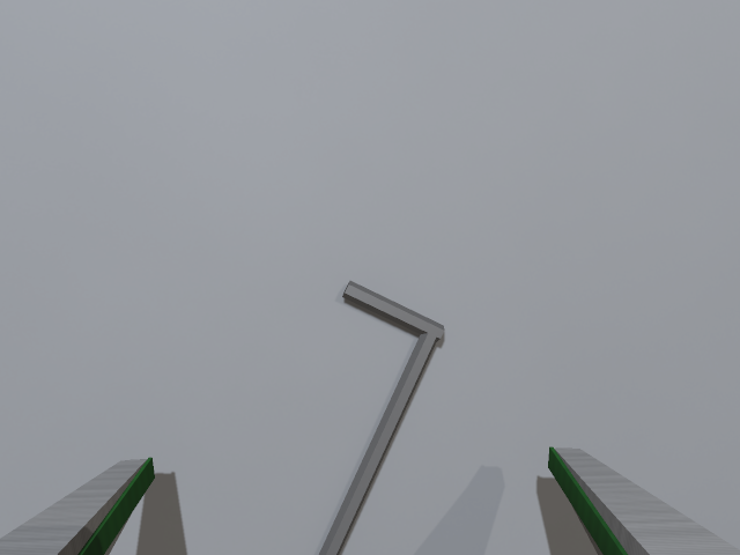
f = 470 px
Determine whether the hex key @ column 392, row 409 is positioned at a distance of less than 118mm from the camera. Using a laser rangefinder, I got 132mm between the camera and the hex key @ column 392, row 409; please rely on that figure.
nope

